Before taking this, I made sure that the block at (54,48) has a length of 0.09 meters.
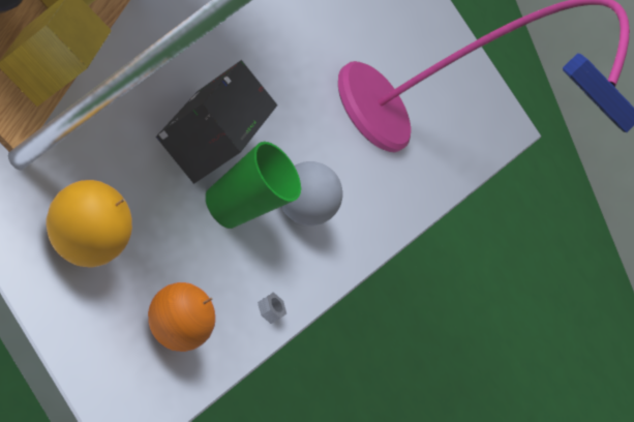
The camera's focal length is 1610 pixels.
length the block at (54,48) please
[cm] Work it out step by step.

Physical size: about 9.0 cm (given)
So the length is 9.0 cm.
